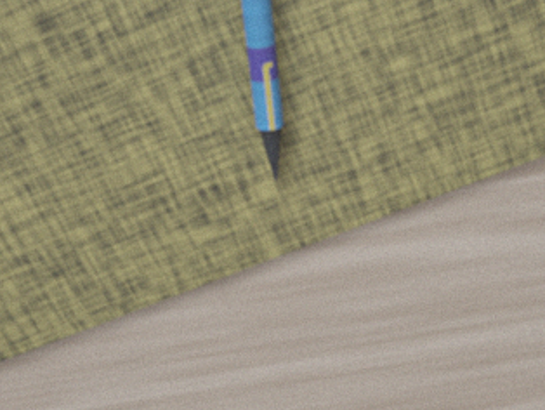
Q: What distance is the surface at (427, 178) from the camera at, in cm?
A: 31 cm
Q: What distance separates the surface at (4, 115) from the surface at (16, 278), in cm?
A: 6 cm
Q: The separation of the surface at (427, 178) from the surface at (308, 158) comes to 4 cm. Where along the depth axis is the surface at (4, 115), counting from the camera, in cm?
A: 32 cm
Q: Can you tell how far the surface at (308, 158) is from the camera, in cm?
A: 33 cm
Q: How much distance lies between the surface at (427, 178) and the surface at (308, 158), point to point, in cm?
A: 4 cm
